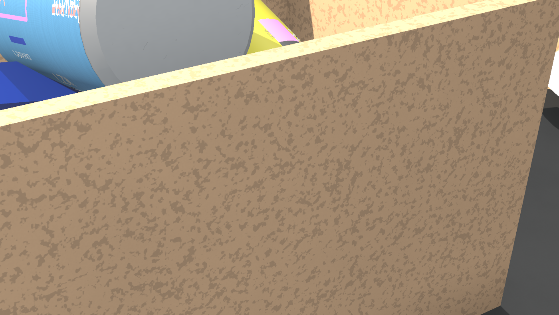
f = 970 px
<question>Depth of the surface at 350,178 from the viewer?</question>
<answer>About 38.8 cm.</answer>
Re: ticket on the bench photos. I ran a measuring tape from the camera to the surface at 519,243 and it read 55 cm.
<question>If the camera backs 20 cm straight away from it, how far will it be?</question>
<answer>75 cm.</answer>
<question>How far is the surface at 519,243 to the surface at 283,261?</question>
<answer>About 21.1 cm.</answer>
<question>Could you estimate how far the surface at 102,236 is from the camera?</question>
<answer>About 32.8 cm.</answer>
